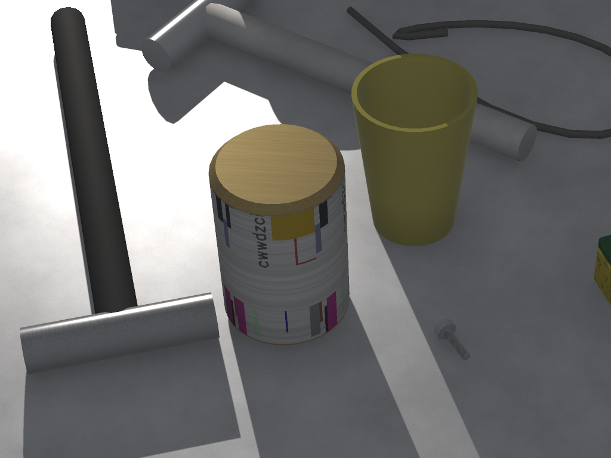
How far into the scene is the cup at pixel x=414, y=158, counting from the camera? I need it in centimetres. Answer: Approximately 84.1cm.
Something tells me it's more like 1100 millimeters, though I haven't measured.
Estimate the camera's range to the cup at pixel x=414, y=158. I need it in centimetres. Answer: Approximately 84.1cm.
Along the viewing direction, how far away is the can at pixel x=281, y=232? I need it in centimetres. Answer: Approximately 78.1cm.
